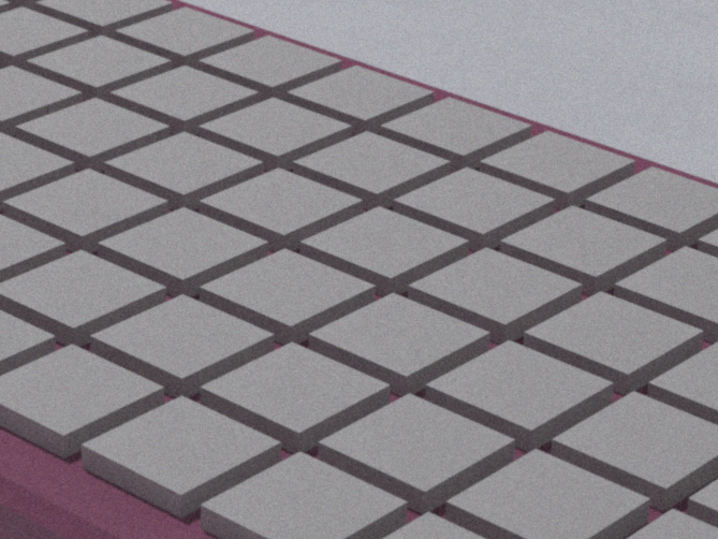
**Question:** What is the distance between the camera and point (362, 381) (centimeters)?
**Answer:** 29.4 cm

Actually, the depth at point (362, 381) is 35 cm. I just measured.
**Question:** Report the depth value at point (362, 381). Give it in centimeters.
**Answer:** 35 cm

